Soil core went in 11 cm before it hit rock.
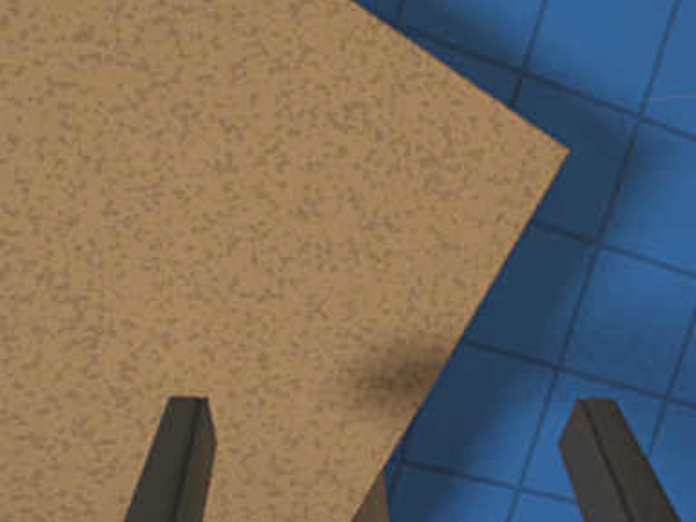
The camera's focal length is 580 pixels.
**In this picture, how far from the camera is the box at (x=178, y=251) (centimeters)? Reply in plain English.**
The box at (x=178, y=251) is at a depth of 12.1 cm.

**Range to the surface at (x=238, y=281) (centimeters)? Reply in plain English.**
The scene depth at the surface at (x=238, y=281) is 12.4 cm.

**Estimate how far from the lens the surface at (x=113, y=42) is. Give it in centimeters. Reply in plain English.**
The camera sees the surface at (x=113, y=42) at a depth of 11.6 cm.

